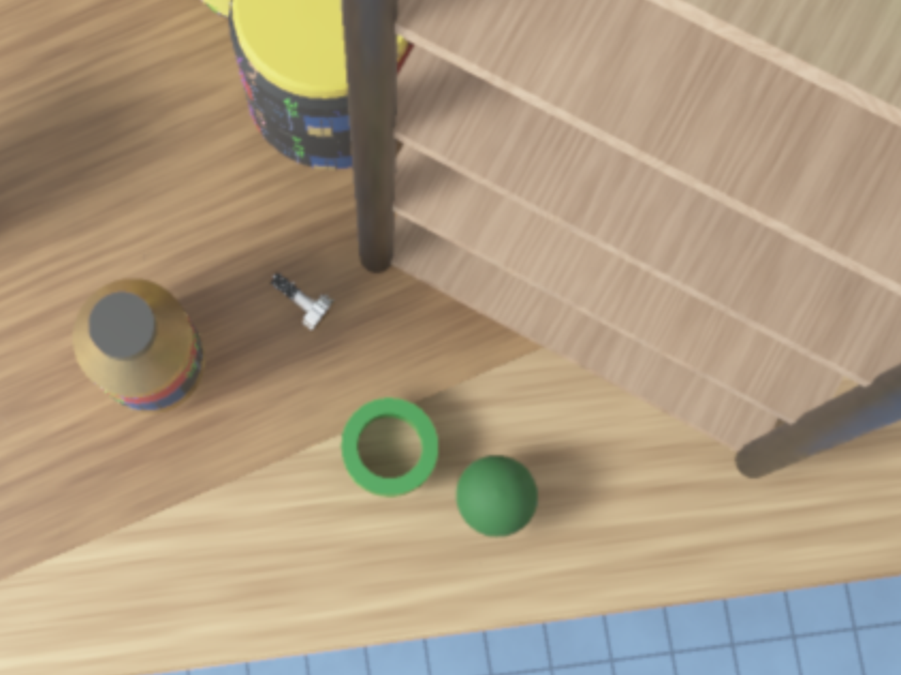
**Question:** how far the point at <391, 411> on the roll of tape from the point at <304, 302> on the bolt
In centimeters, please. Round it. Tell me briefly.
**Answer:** Somewhere around 7 centimeters.

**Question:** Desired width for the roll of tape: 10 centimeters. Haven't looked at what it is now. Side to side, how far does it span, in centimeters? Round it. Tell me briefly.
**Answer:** Looks like 5 centimeters.

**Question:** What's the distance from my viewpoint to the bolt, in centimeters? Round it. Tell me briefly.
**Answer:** Looks like 98 centimeters.

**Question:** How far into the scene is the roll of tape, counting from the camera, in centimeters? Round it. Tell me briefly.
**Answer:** About 96 centimeters from the camera.

